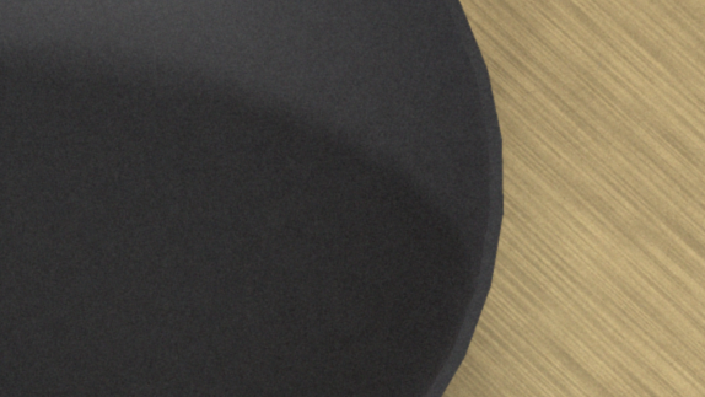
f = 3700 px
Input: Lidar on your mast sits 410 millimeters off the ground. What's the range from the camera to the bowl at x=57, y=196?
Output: 880 millimeters.
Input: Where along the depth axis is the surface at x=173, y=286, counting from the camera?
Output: 871 millimeters.
